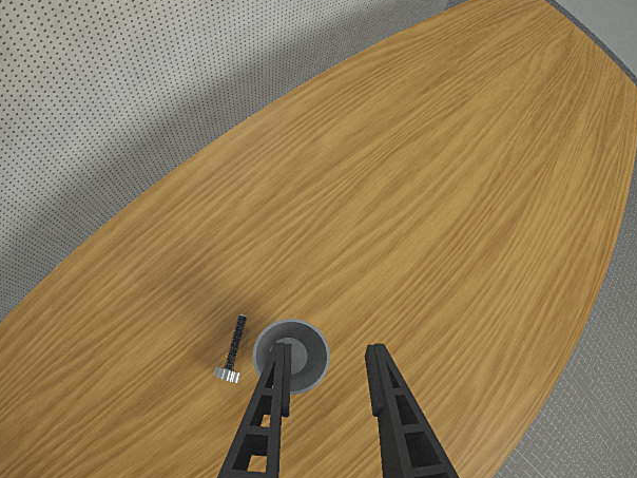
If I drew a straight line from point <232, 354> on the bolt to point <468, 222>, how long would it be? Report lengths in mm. 361 millimetres
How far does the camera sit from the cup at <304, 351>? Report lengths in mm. 376 millimetres
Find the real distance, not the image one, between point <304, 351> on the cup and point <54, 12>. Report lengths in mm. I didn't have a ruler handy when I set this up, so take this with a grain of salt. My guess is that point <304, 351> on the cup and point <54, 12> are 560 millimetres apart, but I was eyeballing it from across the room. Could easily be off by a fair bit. 550 millimetres
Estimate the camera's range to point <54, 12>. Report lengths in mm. 287 millimetres
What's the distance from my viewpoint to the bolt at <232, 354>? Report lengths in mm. 351 millimetres
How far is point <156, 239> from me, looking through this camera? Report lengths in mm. 401 millimetres
